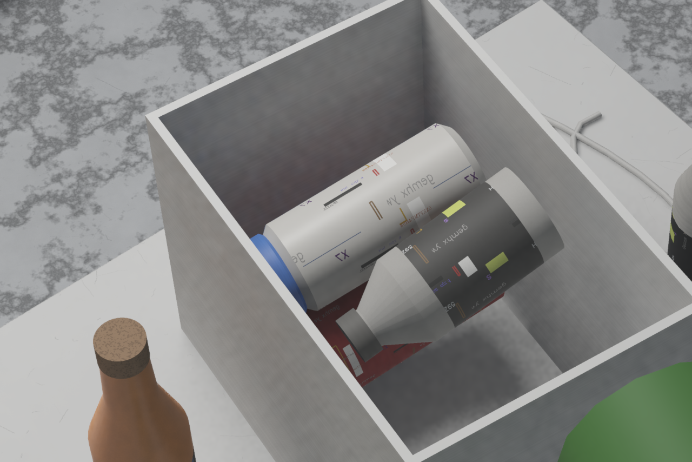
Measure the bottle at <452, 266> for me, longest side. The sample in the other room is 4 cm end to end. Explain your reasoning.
Depth ≈ 135.5 cm
Edge pixels: (349, 342), (539, 204)
Apparent size = √((539 - 349)² + (342 - 204)²) = 235 px
Focal length ≈ 2340 px
True size = depth × apparent size / focal length = 135.5 × 235 / 2340 = 13.6 cm
